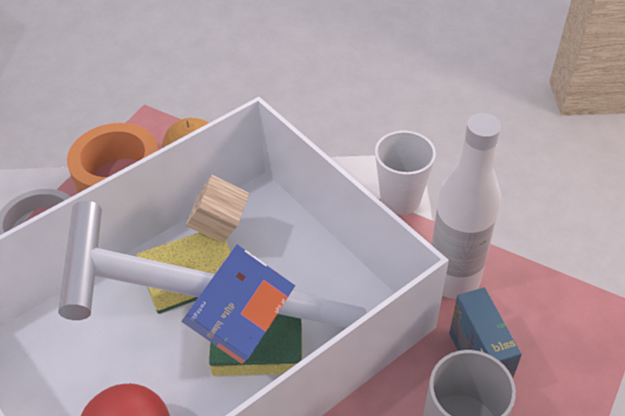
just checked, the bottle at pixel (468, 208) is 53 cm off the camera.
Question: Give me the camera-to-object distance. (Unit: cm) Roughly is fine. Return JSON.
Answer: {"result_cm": 53}

